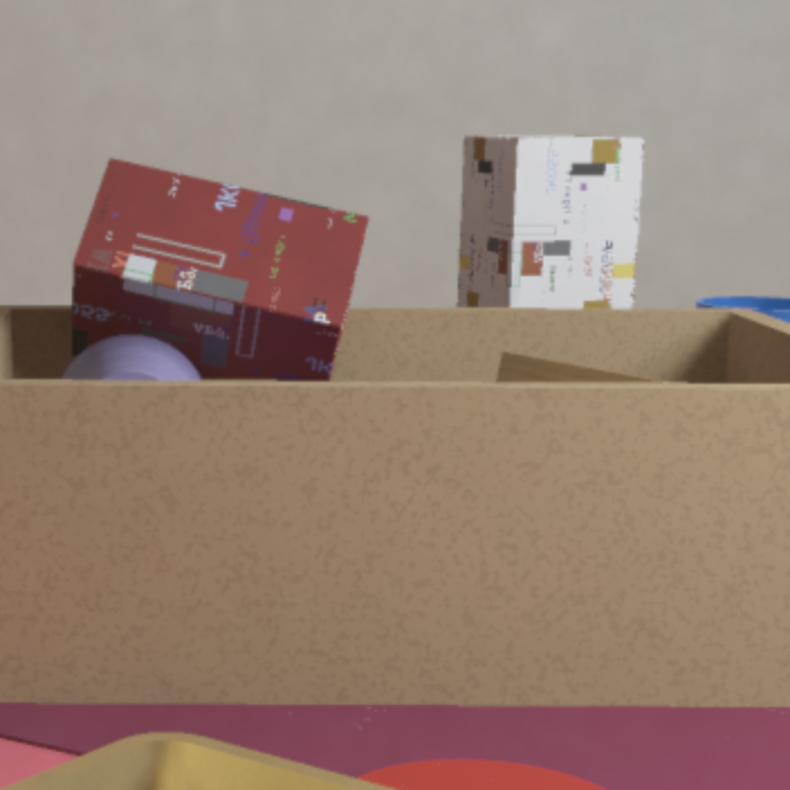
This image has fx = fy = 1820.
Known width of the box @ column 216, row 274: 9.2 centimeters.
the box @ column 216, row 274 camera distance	89.9 centimeters
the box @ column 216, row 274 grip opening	9.2 centimeters
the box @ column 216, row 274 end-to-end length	13.6 centimeters
